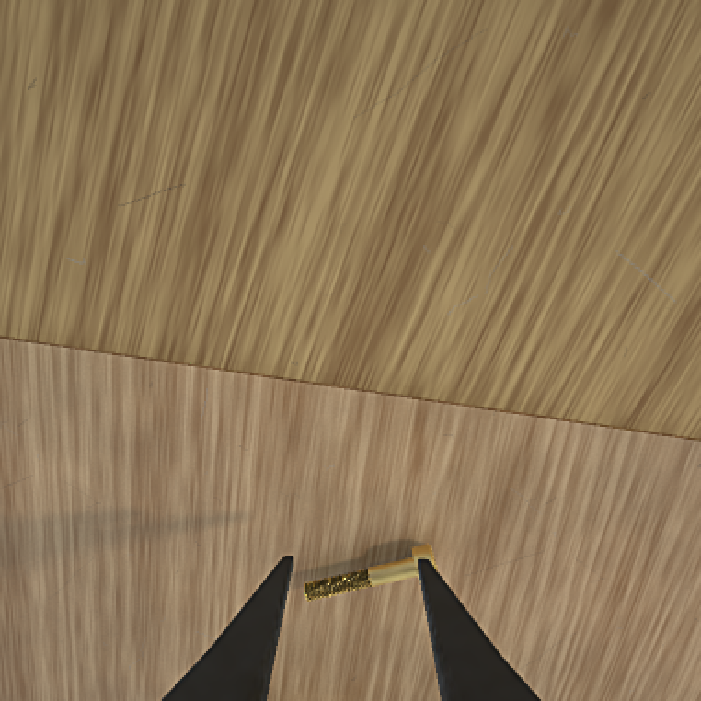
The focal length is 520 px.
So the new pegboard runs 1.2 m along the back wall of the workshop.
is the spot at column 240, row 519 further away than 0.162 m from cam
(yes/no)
yes
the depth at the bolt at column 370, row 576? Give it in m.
around 0.201 m
